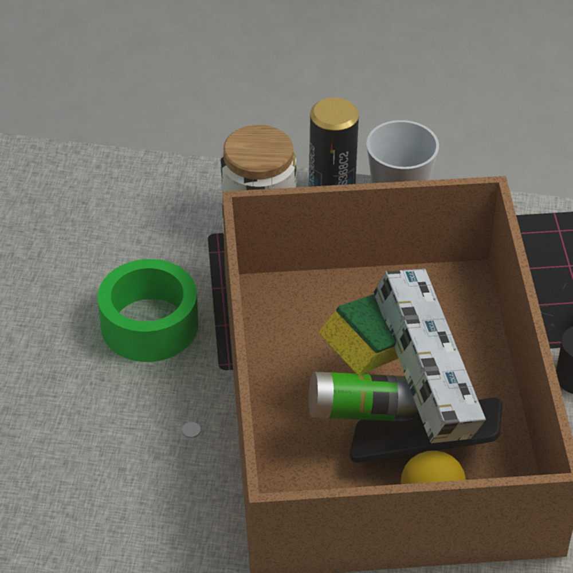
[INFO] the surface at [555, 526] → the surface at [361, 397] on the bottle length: 0.22 meters
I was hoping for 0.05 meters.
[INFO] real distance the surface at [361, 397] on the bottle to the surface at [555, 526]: 0.22 meters
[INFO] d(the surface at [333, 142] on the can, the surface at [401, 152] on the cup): 0.12 meters
